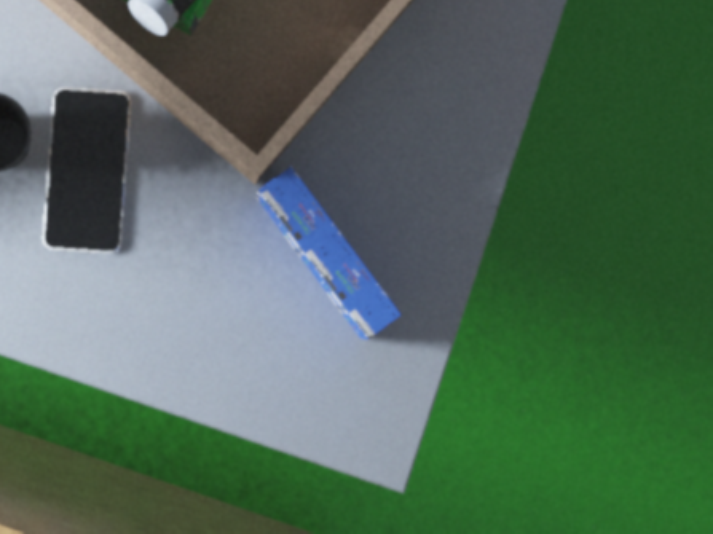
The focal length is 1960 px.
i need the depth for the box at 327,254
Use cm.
176 cm
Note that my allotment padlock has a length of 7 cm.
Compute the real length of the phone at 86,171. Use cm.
15 cm
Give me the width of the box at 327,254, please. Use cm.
4 cm
